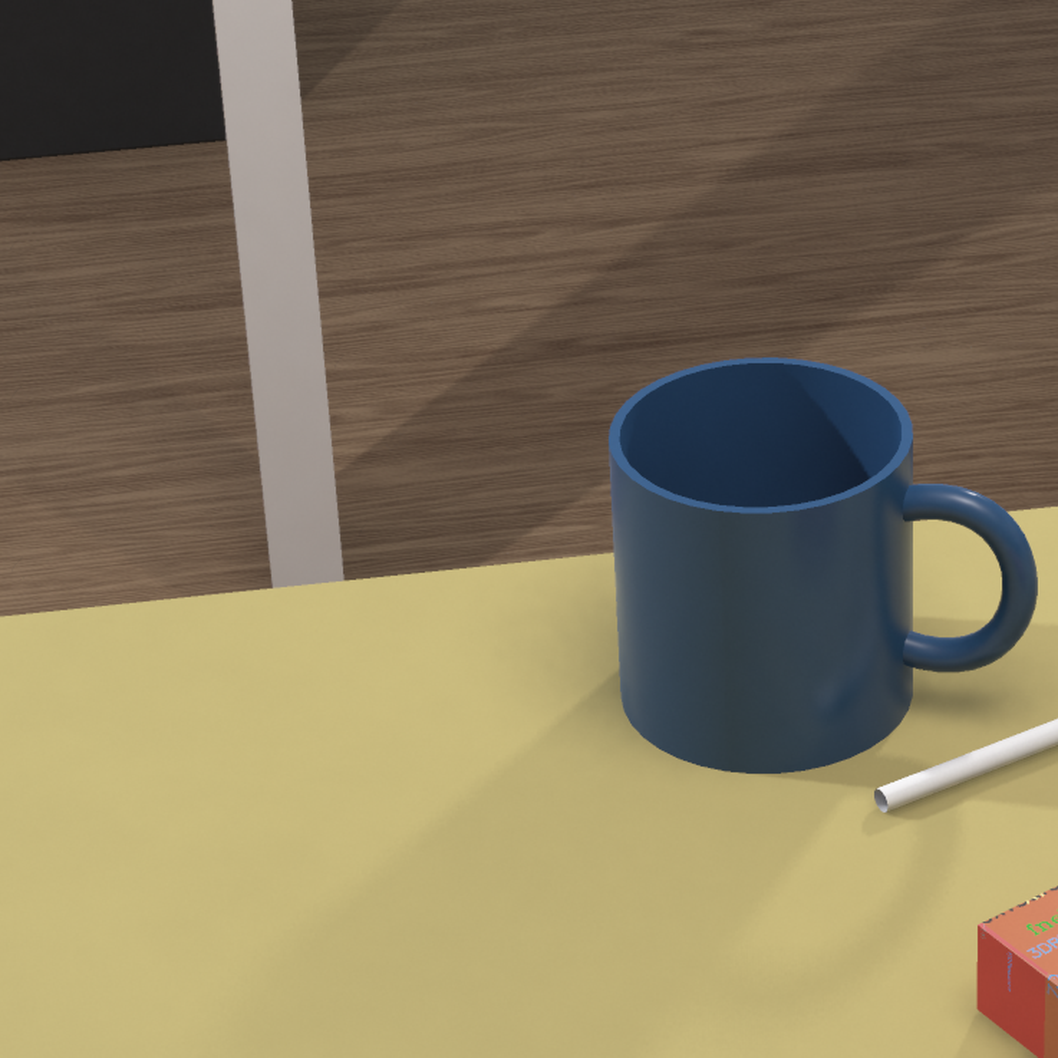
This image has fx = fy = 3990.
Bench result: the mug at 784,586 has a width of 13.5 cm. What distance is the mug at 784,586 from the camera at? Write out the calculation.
Physical span = 13.5 cm (as stated)
Opposite edges: (614, 572), (1032, 552)
Span in pixels = √((1032 - 614)² + (572 - 552)²) = 418 px
Distance = focal length · physical span / span in pixels = 3990 · 13.5 / 418 = 128.9 cm
